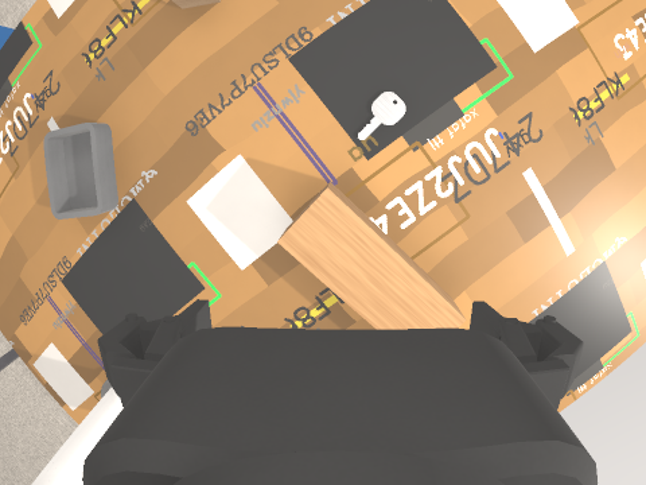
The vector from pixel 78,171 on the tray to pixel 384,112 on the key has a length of 33 cm.
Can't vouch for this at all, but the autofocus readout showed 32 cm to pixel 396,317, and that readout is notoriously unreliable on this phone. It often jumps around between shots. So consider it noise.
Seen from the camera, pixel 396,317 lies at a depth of 33 cm.
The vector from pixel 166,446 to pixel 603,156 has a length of 44 cm.
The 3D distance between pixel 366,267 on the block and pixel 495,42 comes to 25 cm.
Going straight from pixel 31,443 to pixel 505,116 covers 253 cm.
